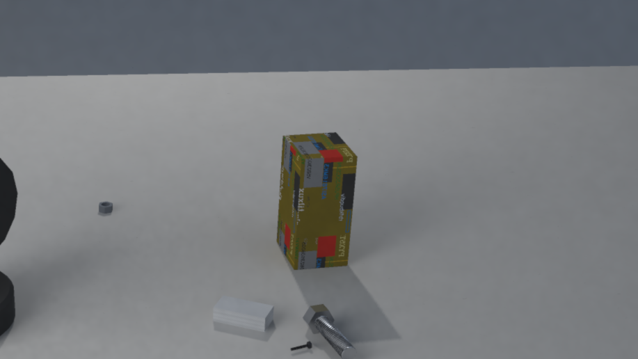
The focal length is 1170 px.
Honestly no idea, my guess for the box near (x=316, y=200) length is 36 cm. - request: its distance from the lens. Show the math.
Real span ≈ 14.8 cm
Endpoints: (312, 267), (320, 133)
Apparent span = √((320 − 312)² + (267 − 133)²) = 134 px
Distance = focal length × real span / apparent span = 1170 × 14.8 / 134 = 129.2 cm
